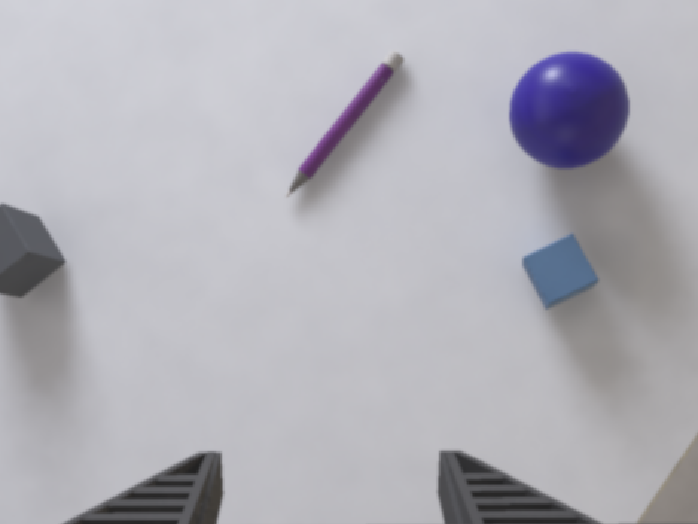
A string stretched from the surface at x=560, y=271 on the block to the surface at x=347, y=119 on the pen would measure 14.3cm.
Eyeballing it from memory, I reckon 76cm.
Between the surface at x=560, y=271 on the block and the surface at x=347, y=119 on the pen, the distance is 14.3cm.
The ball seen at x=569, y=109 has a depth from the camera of 33.9cm.
